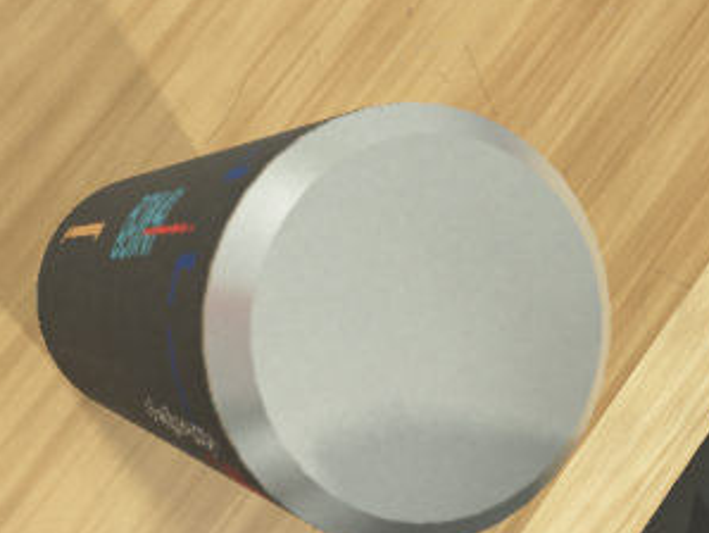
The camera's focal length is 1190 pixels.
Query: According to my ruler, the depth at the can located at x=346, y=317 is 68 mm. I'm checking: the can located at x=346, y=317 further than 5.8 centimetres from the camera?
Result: Yes.
